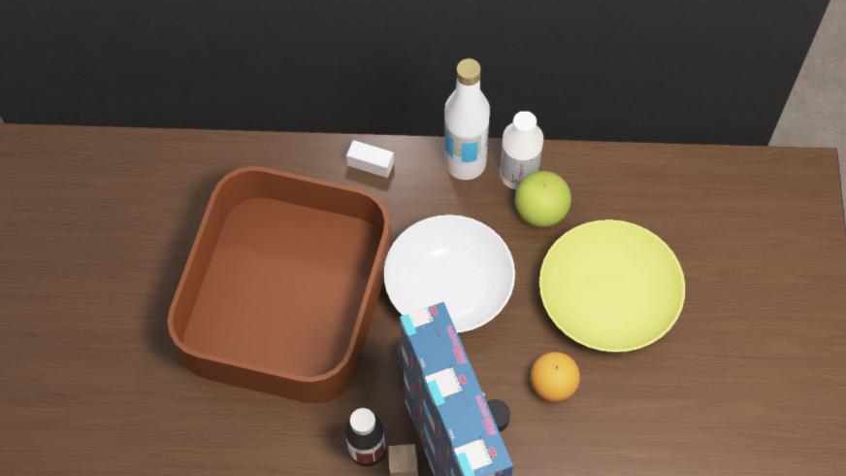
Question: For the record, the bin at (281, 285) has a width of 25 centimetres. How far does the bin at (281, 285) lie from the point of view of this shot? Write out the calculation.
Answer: Physical size ≈ 25.0 cm (given)
Edge pixels: (188, 260), (375, 307)
Size in the image = √((375 − 188)² + (307 − 260)²) = 193 px
Focal length ≈ 1330 px
Distance from the camera = focal length × physical size ÷ size in the image = 1330 × 25.0 ÷ 193 = 172.3 cm
